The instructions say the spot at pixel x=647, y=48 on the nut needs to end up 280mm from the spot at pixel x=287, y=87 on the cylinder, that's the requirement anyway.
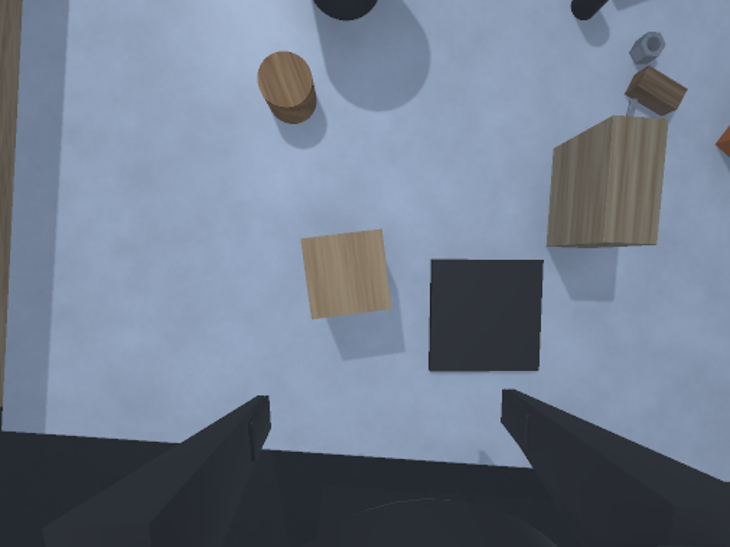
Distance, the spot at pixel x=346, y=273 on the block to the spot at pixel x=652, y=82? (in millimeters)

About 303 mm.

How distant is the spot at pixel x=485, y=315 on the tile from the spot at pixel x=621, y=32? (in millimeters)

I get 272 mm.

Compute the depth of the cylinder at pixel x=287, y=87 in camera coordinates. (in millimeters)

Close to 203 mm.

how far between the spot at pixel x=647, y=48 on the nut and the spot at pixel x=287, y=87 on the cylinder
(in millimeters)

The distance is about 299 mm.

